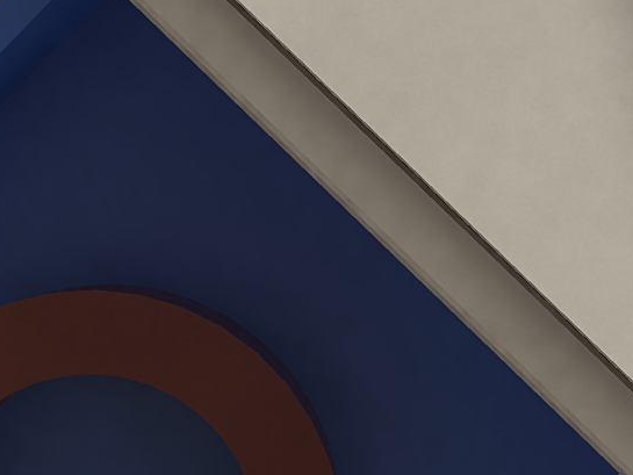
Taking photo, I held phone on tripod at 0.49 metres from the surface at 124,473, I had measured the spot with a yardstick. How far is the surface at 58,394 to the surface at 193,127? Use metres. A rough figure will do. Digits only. 0.06
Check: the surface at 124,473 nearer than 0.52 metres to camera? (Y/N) Y
